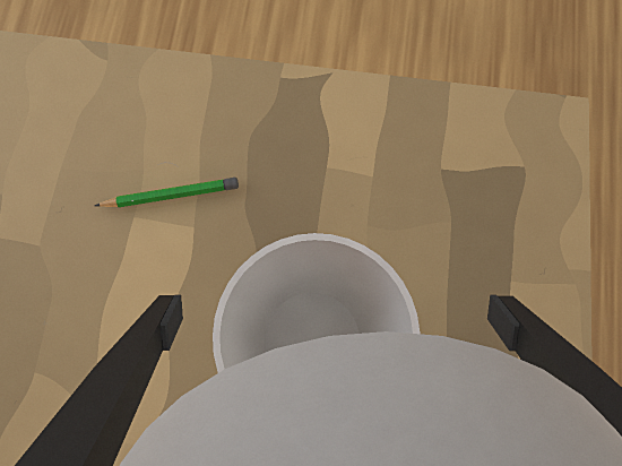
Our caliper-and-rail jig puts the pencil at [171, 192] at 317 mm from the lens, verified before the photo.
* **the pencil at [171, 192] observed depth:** 317 mm
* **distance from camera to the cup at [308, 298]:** 307 mm
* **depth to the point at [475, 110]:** 341 mm
